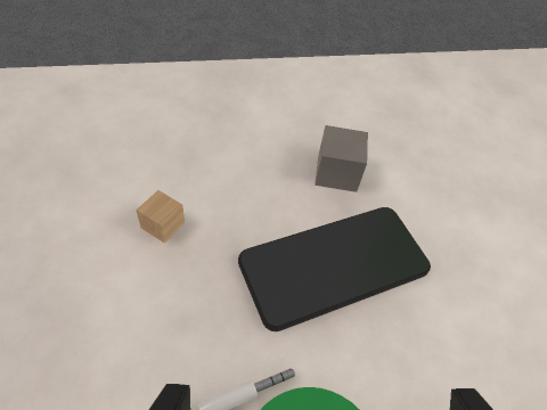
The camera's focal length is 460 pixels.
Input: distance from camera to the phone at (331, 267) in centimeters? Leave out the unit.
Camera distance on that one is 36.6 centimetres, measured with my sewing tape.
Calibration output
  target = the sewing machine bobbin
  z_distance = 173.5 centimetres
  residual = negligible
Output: 36.6
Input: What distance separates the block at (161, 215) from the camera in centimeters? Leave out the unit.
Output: 36.2
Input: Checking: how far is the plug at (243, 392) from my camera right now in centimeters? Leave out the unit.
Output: 29.9
